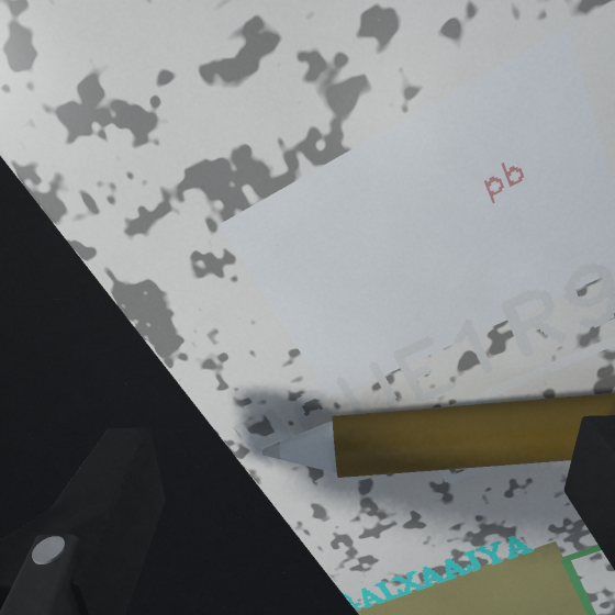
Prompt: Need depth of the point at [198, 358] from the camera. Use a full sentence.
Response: Along the camera's viewing axis, the point at [198, 358] is 0.125 m out.

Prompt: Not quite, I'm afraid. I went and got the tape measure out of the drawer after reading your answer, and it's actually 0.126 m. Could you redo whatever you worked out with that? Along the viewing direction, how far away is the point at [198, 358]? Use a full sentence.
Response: The point at [198, 358] has a depth from the camera of 0.126 m.

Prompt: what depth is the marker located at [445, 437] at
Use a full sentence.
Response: The marker located at [445, 437] sits 0.118 m from the camera.

